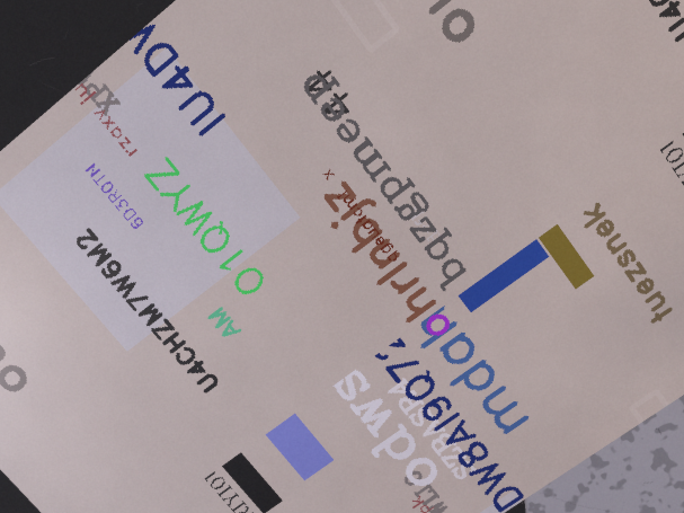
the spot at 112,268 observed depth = 203 millimeters
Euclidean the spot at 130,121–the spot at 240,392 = 100 millimeters
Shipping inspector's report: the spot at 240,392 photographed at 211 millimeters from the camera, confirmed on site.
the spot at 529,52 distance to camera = 187 millimeters
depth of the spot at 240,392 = 211 millimeters
